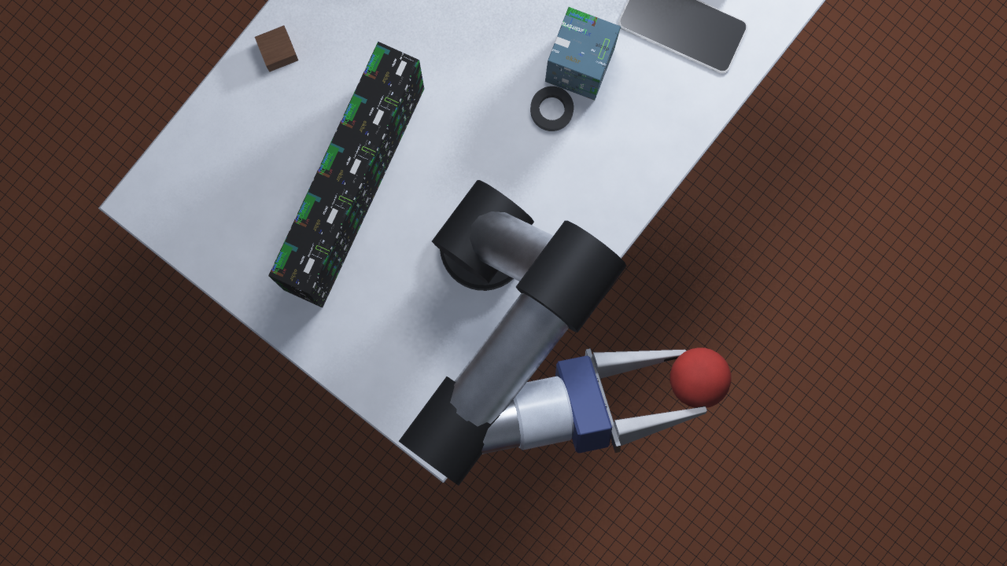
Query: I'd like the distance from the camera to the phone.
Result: 2.72m
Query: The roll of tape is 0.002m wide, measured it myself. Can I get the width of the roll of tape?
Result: Roughly 0.05m. The 0.002m figure must have the wrong number or unit.
